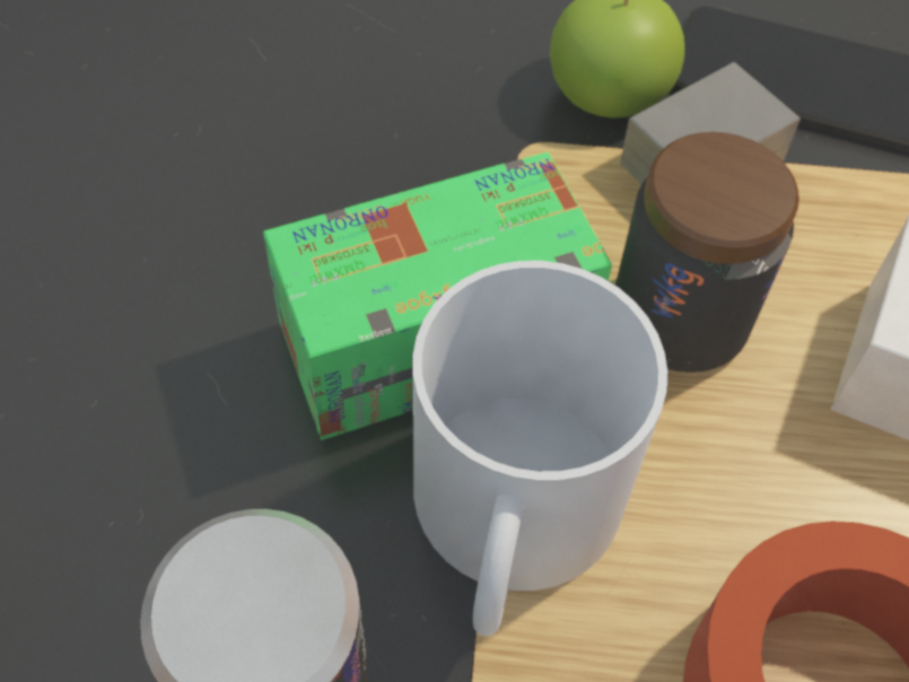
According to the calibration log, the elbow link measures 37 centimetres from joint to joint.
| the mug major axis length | 13.6 centimetres |
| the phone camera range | 63.8 centimetres |
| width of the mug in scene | 8.8 centimetres |
